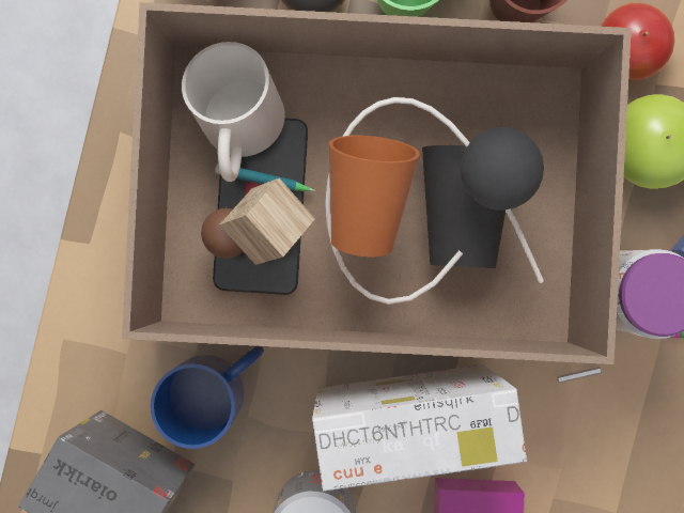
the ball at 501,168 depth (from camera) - 96.6 centimetres
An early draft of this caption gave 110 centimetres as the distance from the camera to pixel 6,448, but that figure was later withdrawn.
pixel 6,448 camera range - 175.8 centimetres
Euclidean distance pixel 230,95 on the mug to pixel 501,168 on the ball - 27.6 centimetres
